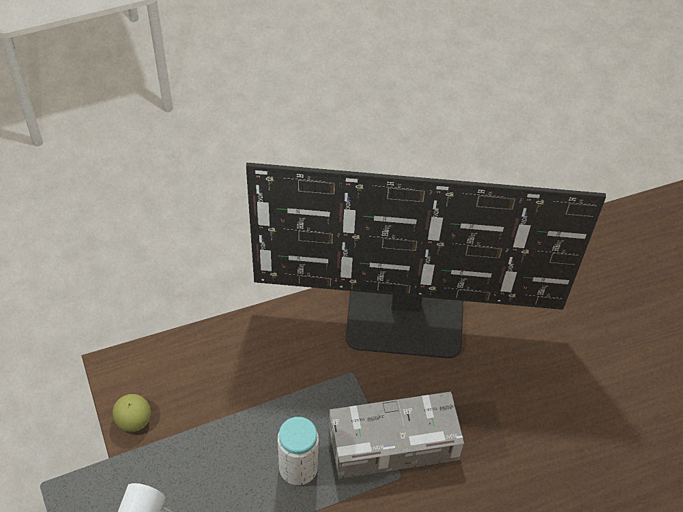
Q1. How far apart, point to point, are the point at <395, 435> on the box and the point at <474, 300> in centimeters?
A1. roughly 31 cm

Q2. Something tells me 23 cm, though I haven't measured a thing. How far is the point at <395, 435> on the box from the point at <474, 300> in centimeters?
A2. roughly 31 cm

